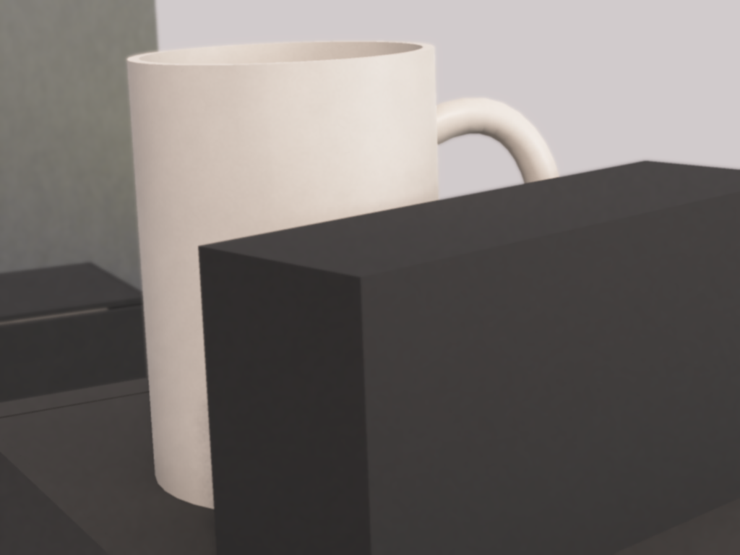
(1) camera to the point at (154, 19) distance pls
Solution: The point at (154, 19) is at a depth of 5254 mm.
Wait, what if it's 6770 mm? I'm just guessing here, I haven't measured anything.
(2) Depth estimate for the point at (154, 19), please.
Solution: The z-distance from the camera to the point at (154, 19) is 5254 mm.
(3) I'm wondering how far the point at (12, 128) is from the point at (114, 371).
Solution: The Euclidean distance from the point at (114, 371) to the point at (12, 128) measures 2495 mm.
